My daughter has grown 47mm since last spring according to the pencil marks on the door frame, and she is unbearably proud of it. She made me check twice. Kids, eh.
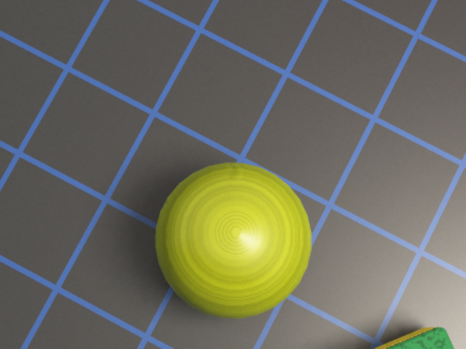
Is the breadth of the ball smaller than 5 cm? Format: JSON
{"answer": false}
